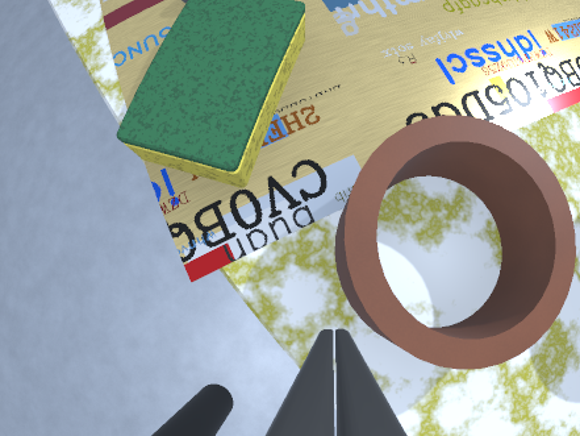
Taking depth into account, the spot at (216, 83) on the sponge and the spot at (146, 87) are 34 mm apart.
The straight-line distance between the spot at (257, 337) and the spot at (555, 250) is 818 mm.
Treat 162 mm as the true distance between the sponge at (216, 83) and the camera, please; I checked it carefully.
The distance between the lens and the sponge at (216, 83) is 162 mm.
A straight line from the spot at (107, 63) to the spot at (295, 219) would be 154 mm long.
